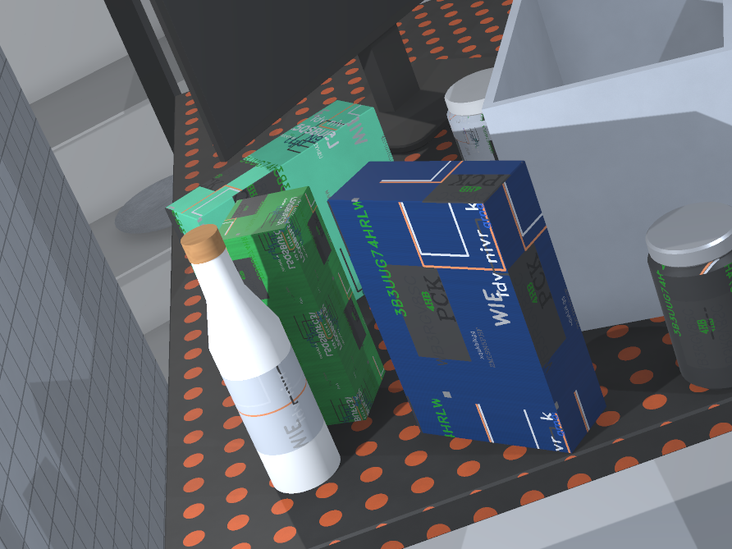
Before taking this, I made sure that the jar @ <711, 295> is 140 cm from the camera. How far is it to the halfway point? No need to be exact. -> 70 cm.
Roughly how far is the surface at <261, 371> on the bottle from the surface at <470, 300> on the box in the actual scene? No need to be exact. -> 23 cm.
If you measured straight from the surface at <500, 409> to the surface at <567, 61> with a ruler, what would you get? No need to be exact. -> 57 cm.
